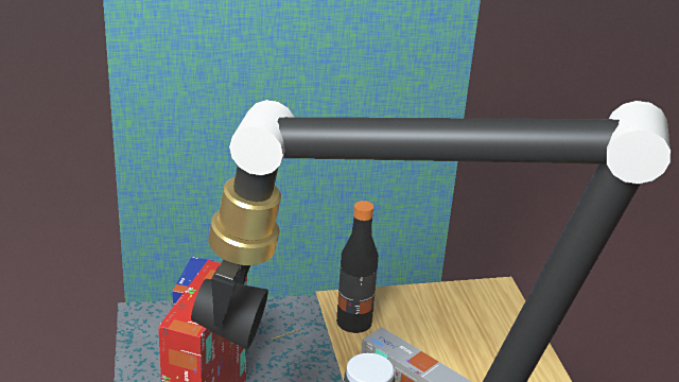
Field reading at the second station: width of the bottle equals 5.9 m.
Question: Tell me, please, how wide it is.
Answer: That 5.9 m doesn't fit this picture. I'd estimate 0.06 m.

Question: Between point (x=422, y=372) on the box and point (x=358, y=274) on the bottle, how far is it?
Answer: 0.19 m

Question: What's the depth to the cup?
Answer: 1.24 m

